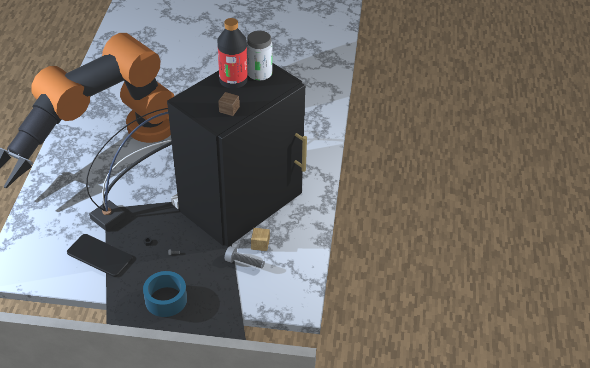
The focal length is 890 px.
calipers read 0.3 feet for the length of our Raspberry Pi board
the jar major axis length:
0.4 feet
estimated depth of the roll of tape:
6.9 feet
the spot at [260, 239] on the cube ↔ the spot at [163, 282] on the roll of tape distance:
0.8 feet
